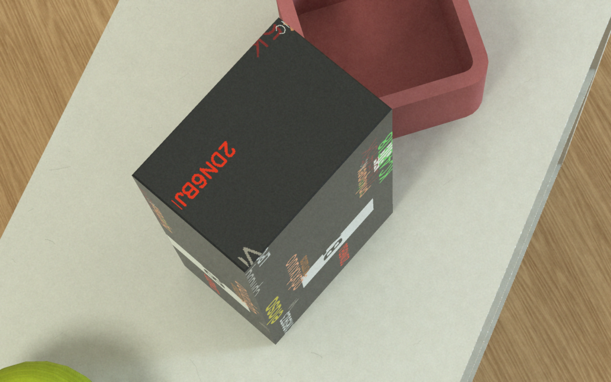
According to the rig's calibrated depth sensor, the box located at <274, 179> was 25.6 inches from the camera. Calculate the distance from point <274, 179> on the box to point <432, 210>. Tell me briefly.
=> Straight-line distance, point <274, 179> on the box to point <432, 210>: 7.5 inches.
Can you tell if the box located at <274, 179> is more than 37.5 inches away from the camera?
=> no
